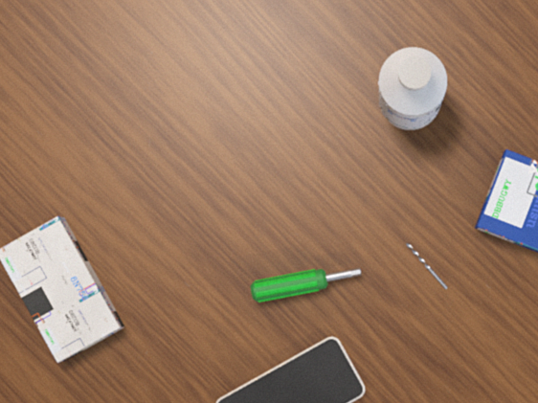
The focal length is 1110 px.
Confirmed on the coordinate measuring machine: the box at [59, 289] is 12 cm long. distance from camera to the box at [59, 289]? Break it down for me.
Physical size = 12.0 cm, as given
Edge pixels: (29, 233), (91, 345)
Size in pixels = sqrt((91 - 29)**2 + (345 - 233)**2) = 128 px
Distance from the camera = focal length * physical size / size in pixels = 1110 * 12.0 / 128 = 104.1 cm
